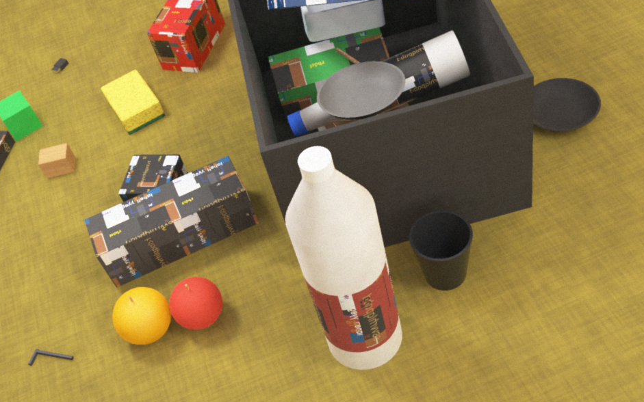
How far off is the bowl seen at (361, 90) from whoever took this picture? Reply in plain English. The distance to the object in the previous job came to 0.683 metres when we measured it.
The distance between the lens and the bowl seen at (361, 90) is 1.033 metres.

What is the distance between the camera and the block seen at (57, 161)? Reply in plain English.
The block seen at (57, 161) has a depth from the camera of 1.236 metres.

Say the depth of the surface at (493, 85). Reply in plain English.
Seen from the camera, the surface at (493, 85) lies at a depth of 0.897 metres.

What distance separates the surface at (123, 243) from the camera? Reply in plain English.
The camera sees the surface at (123, 243) at a depth of 1.053 metres.

